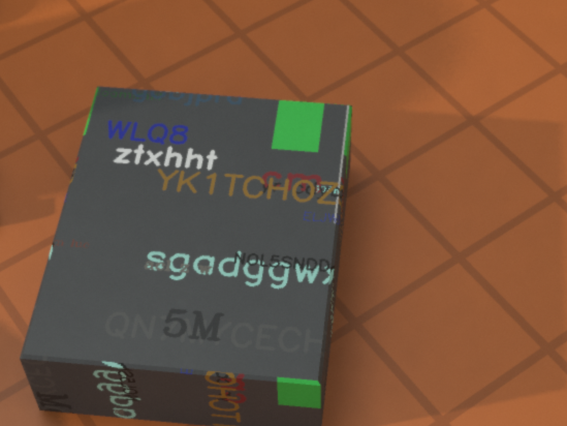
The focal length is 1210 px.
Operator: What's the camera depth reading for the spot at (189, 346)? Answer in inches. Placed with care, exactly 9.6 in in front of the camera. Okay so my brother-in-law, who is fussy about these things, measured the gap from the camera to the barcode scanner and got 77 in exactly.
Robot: 9.6 in
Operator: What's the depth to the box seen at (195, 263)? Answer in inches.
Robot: approximately 10.1 in
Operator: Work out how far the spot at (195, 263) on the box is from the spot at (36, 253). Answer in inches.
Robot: approximately 2 in
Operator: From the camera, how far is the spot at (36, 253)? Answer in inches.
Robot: approximately 11.3 in
